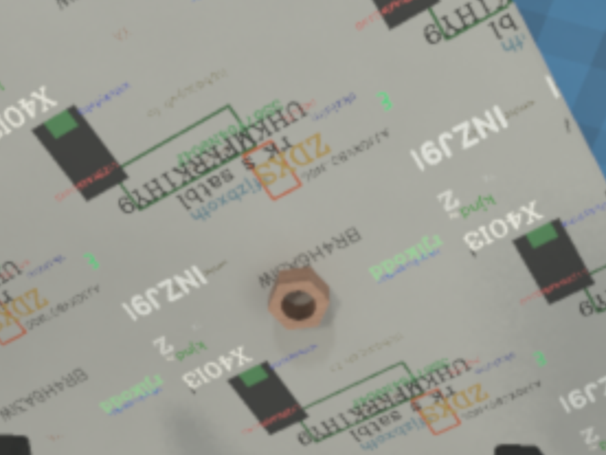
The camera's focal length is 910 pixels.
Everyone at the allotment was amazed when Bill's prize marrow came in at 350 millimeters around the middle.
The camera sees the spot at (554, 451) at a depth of 183 millimeters.
